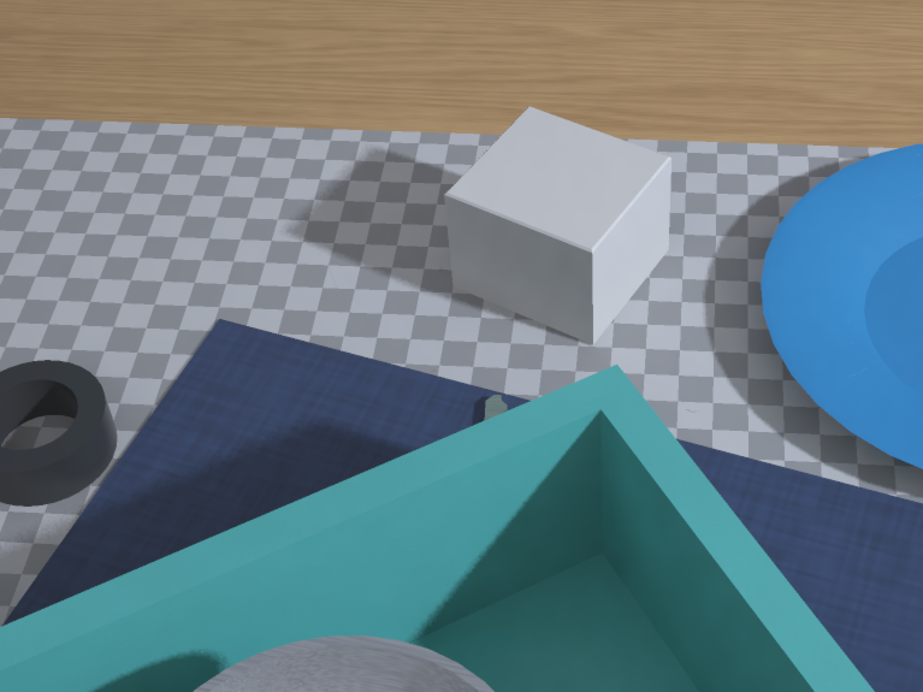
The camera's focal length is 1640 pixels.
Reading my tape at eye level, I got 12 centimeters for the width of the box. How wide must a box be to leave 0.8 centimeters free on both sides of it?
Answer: 13.6 centimeters
